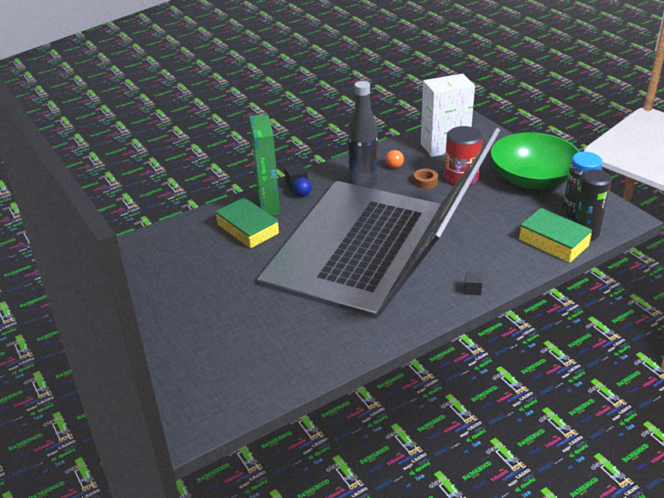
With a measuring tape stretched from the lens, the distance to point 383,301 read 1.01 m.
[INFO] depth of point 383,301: 1.01 m.
